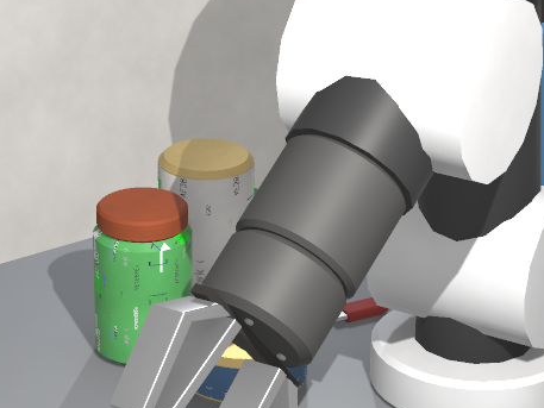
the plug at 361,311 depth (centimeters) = 161.9
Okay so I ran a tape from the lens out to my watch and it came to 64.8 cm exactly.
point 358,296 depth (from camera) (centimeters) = 165.7
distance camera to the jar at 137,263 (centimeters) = 151.3
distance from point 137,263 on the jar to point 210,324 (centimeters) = 32.1
